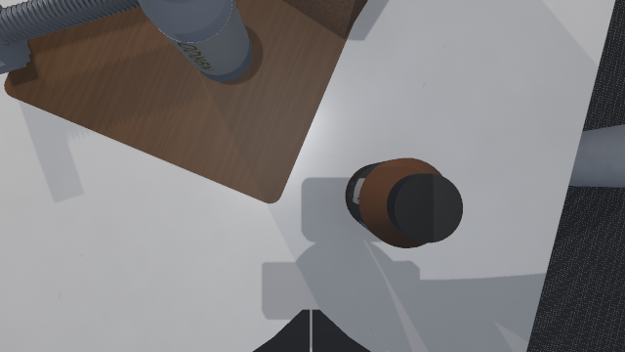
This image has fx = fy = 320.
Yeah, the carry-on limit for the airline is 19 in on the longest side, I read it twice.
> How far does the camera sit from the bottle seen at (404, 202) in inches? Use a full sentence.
The bottle seen at (404, 202) sits 5.5 in from the camera.
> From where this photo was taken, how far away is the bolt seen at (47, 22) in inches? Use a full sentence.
Relative to the camera, the bolt seen at (47, 22) sits at a depth of 8 in.
